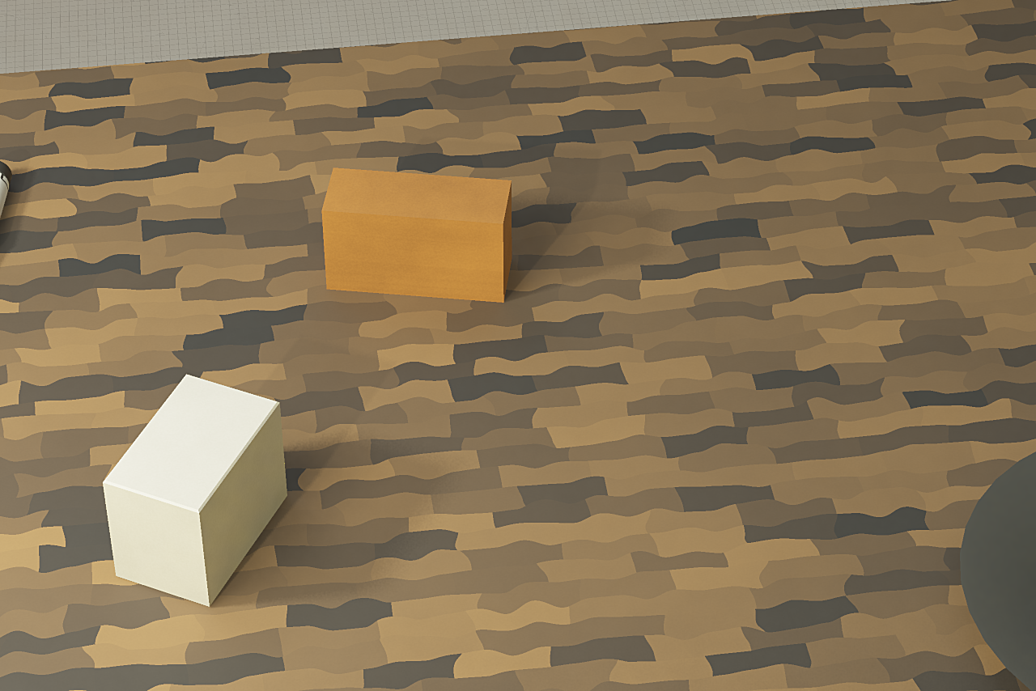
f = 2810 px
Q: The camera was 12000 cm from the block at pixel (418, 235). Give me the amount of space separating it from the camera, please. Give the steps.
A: 12000 cm can't be right, so I'll go by the picture.
True span ≈ 5.5 cm
Endpoints: (412, 295), (421, 174)
Span in pixels = √((421 − 412)² + (295 − 174)²) = 121 px
Depth = focal length × true span ÷ span in pixels = 2810 × 5.5 ÷ 121 = 127.7 cm
